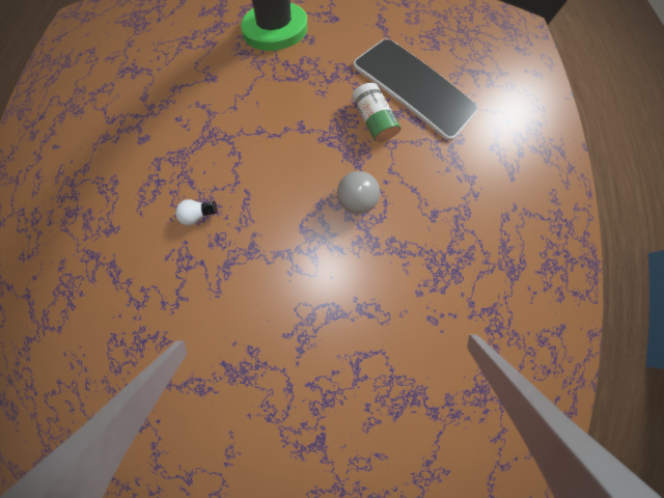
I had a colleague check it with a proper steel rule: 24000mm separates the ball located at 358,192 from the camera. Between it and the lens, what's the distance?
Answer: About 294mm, going by the photo. Is 24000mm a typo?
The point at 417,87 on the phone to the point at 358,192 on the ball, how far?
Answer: 178mm
